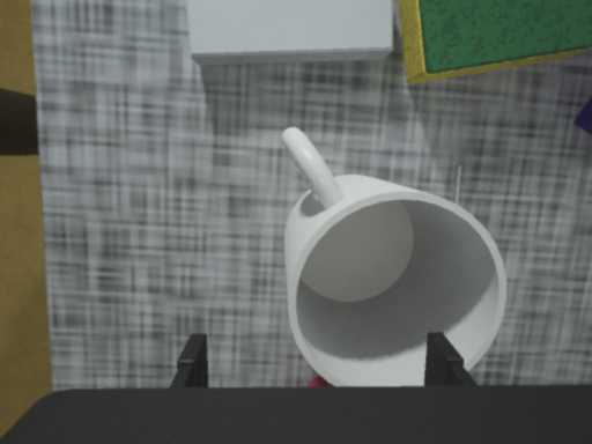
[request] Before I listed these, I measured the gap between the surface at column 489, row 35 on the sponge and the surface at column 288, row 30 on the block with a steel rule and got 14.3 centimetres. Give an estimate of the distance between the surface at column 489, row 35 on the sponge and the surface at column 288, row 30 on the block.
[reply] 14.3 centimetres
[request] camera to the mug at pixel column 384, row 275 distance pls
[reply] 35.2 centimetres
